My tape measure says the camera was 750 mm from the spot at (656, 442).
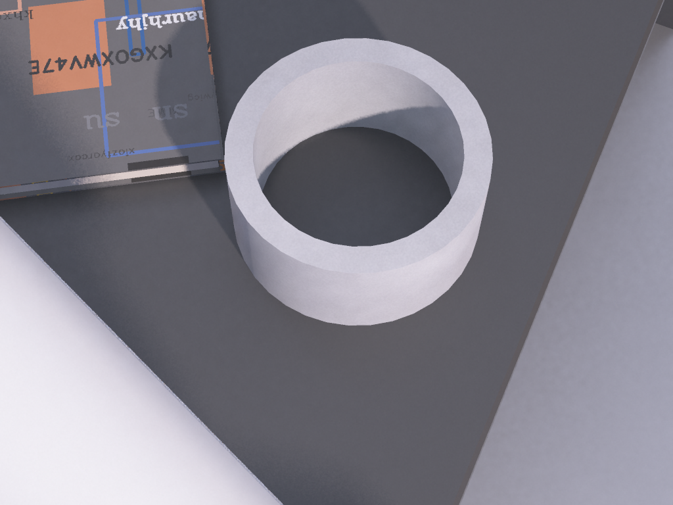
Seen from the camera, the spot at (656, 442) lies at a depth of 750 mm.
